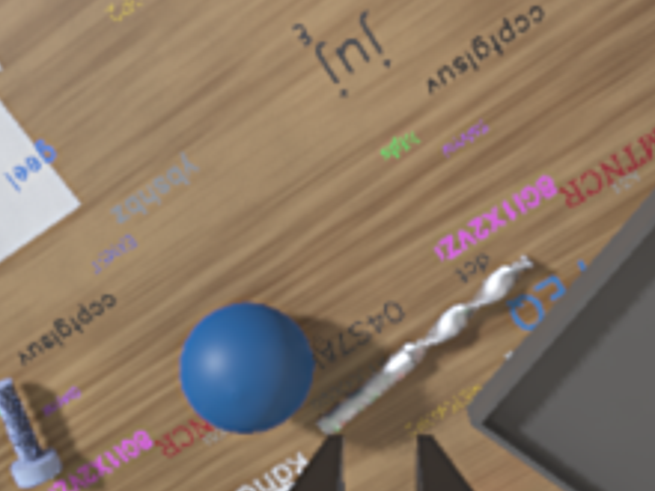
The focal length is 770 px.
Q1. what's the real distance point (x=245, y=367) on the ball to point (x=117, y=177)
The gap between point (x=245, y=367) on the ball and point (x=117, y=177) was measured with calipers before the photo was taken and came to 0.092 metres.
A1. 0.092 metres

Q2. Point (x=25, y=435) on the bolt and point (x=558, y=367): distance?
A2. roughly 0.218 metres

